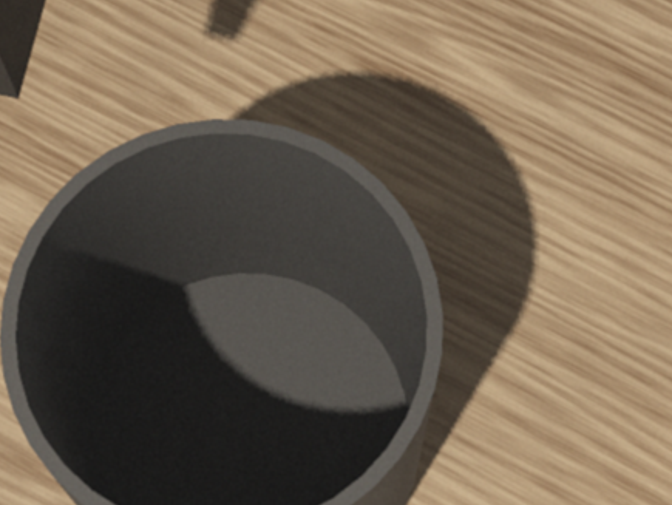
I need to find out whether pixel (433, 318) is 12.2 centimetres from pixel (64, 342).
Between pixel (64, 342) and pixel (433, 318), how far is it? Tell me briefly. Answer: Somewhere around 9.6 centimetres.
